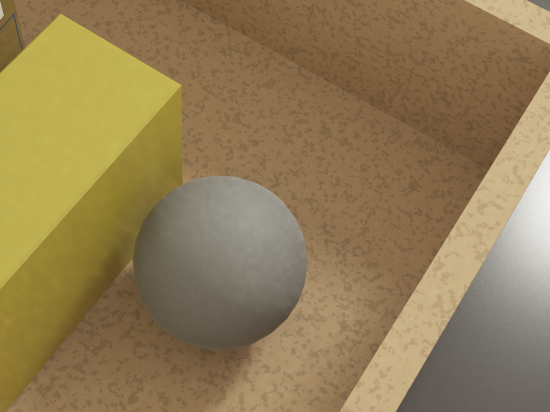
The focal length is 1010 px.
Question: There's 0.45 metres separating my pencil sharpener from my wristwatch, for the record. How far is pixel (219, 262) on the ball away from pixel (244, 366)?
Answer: 0.052 metres.

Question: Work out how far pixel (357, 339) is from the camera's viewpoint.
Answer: 0.327 metres.

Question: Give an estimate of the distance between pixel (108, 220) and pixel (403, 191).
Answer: 0.111 metres.

